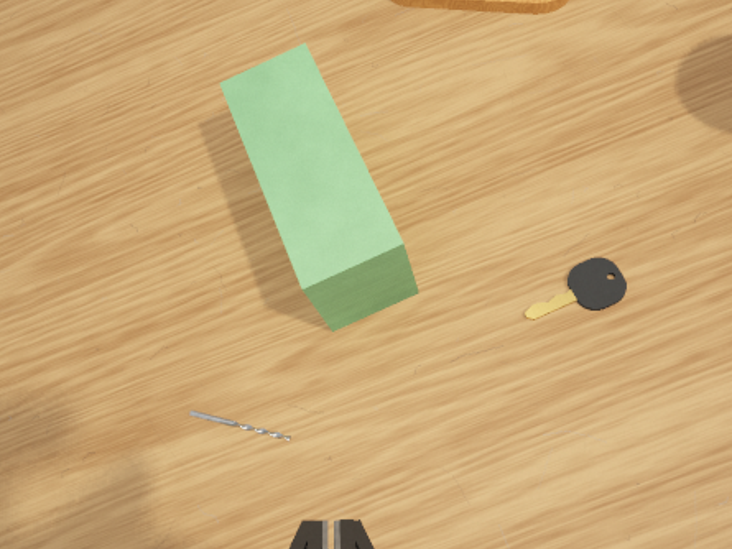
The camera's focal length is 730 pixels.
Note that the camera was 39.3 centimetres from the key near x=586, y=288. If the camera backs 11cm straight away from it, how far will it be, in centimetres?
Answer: 50.3cm
